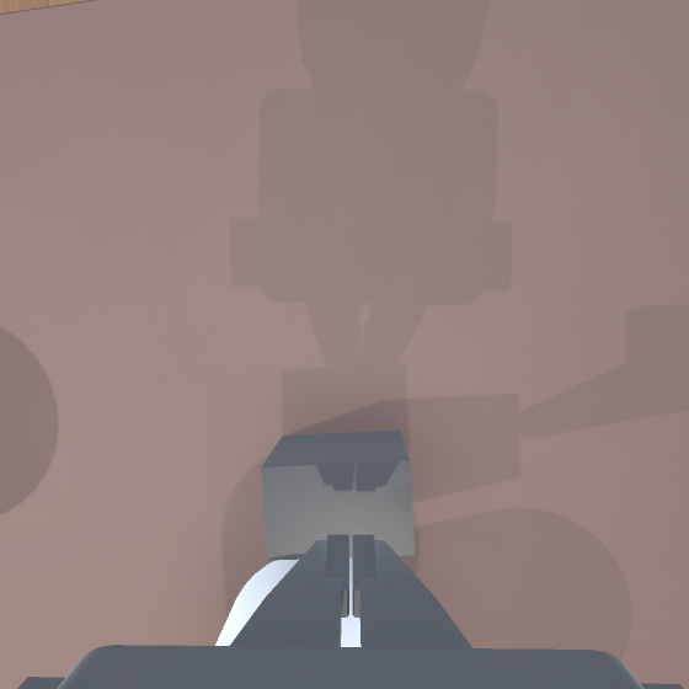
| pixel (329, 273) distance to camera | 20.8 cm. |
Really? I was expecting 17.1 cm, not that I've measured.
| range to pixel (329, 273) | 20.8 cm. |
